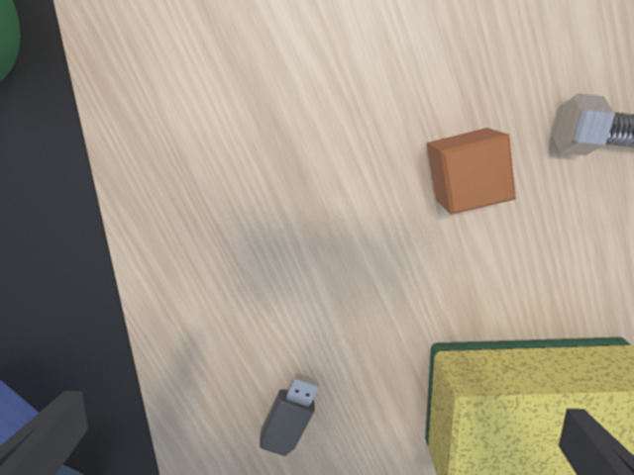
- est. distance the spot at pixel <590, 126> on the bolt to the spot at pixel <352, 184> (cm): 8.7
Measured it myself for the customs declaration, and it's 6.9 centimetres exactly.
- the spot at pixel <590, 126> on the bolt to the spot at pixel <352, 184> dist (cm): 6.9
